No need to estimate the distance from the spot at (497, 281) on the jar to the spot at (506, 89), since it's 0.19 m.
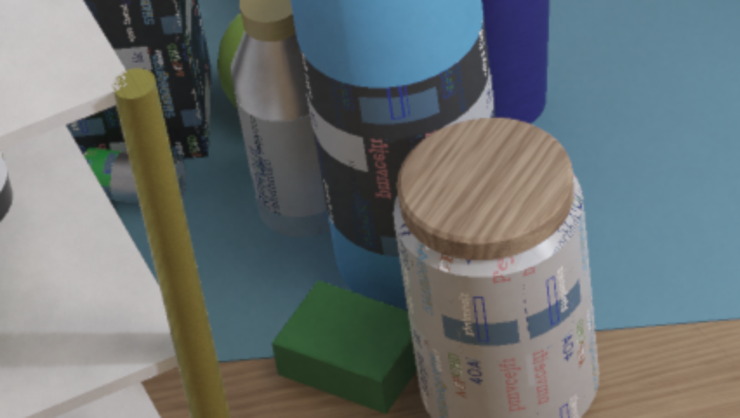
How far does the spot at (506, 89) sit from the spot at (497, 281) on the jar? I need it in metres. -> 0.19 m
